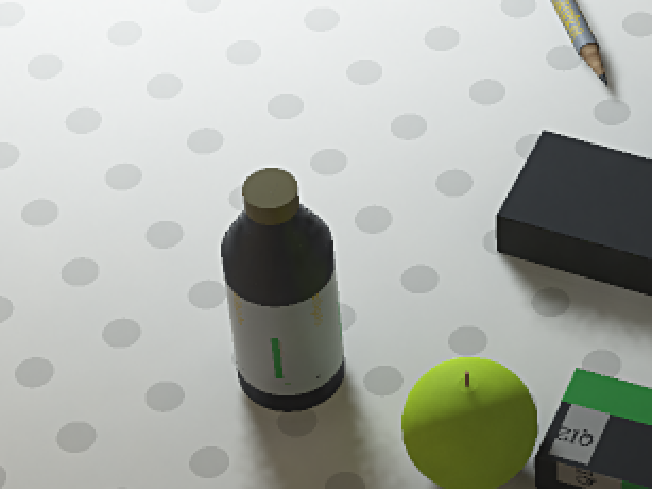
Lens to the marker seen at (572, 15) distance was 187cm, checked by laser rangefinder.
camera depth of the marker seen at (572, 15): 187cm
